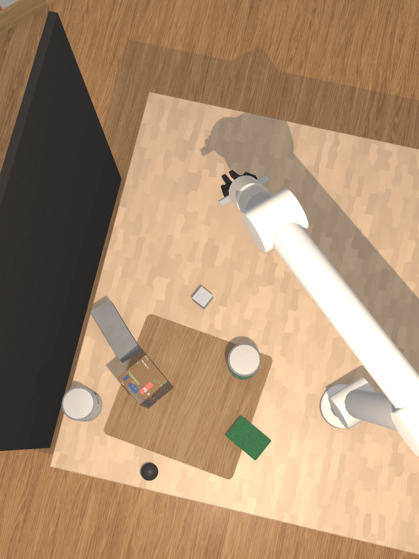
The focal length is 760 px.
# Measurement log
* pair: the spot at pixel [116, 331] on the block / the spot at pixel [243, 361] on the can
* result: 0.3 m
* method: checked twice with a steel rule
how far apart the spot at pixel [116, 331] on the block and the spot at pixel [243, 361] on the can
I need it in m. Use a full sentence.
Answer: From the spot at pixel [116, 331] on the block to the spot at pixel [243, 361] on the can it is 0.3 m.
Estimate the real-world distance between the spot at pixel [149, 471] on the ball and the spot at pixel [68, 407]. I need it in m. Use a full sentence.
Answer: The Euclidean distance from the spot at pixel [149, 471] on the ball to the spot at pixel [68, 407] measures 0.23 m.
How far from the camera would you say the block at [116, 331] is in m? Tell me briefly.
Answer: The block at [116, 331] sits 1.72 m from the camera.
